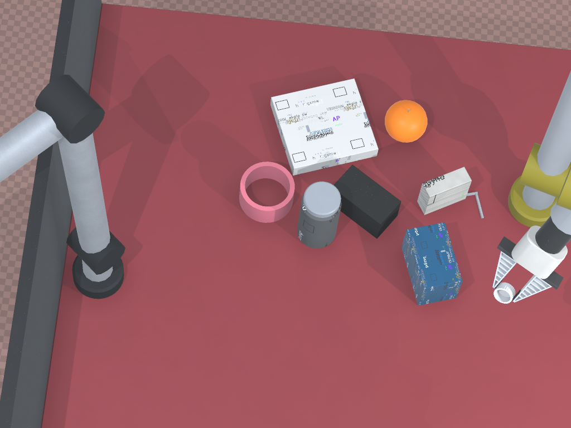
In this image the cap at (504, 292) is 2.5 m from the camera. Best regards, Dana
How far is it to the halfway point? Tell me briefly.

It works out to 1.25 m.

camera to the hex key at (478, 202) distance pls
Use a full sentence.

The camera sees the hex key at (478, 202) at a depth of 2.9 m.

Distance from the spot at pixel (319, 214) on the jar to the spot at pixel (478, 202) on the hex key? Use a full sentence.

A straight line from the spot at pixel (478, 202) on the hex key to the spot at pixel (319, 214) on the jar would be 0.3 m long.

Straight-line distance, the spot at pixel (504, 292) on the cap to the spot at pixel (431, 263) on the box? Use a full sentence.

The Euclidean distance from the spot at pixel (504, 292) on the cap to the spot at pixel (431, 263) on the box measures 0.29 m.

